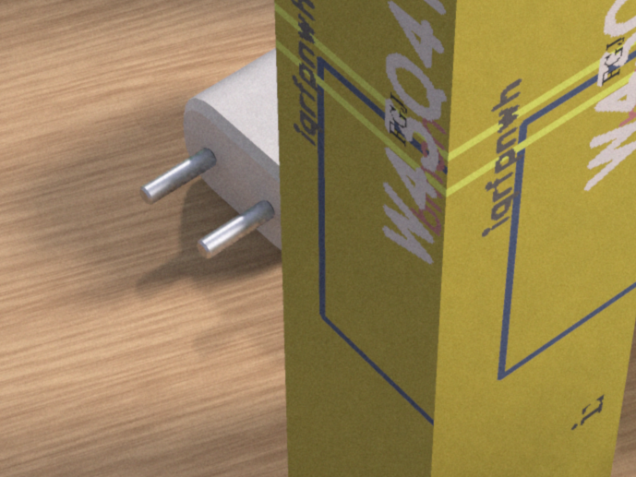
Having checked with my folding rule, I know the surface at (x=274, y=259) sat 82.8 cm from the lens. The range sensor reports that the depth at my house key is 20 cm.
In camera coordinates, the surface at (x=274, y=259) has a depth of 82.8 cm.
